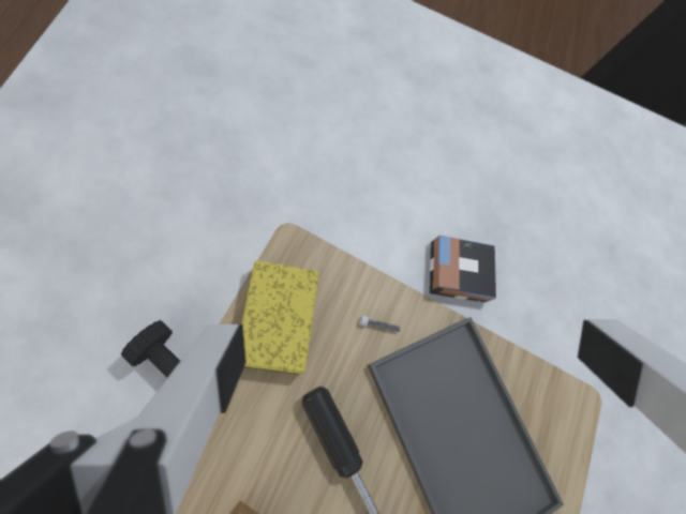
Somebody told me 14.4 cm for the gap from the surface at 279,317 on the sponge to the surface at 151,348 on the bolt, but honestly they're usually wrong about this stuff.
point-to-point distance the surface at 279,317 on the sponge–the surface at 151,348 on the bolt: 10 cm
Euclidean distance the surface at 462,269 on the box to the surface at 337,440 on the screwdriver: 19.8 cm
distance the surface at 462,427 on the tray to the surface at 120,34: 51.3 cm
